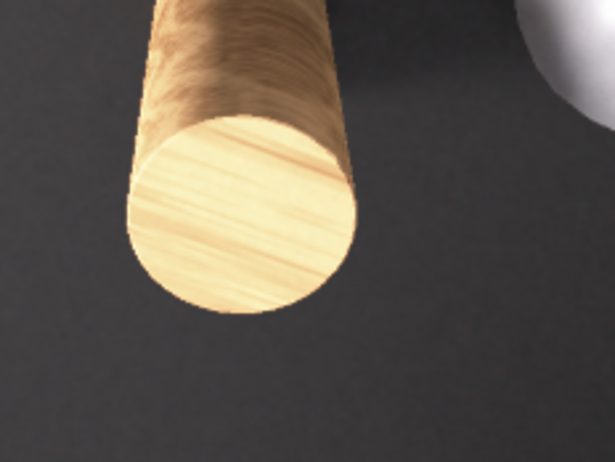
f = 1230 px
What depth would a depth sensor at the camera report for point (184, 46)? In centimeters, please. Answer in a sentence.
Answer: I'd say 19.8 centimetres.
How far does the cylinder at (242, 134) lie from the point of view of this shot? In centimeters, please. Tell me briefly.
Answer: Roughly 17.3 centimetres.
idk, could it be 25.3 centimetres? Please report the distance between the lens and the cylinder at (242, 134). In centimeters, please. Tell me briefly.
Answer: Maybe 17.3 centimetres.
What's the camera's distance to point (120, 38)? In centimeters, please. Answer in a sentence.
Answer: It's 24.3 centimetres away.
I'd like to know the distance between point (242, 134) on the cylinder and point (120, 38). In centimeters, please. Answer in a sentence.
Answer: They're about 7.9 centimetres apart.
